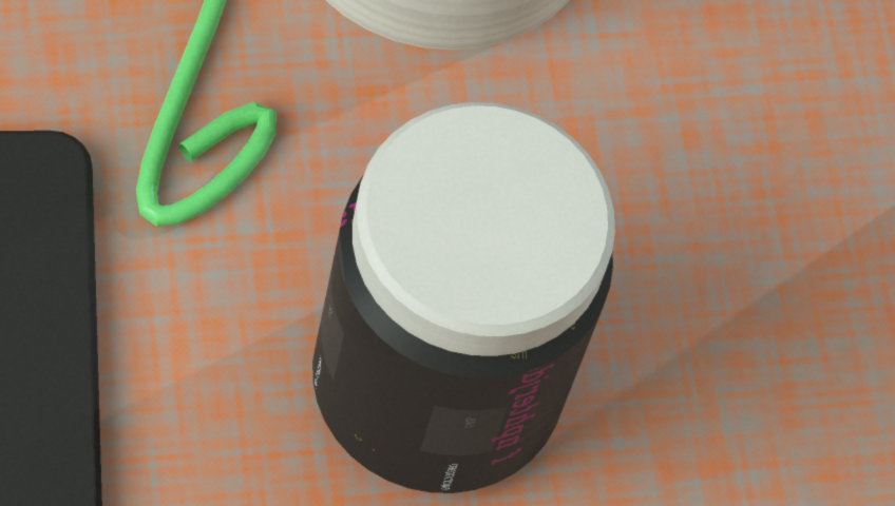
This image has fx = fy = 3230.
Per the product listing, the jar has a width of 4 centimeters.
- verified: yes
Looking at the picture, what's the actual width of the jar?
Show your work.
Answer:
Actual size = 4.0 cm, as given
There's nothing to calculate: the width is 4.0 cm.
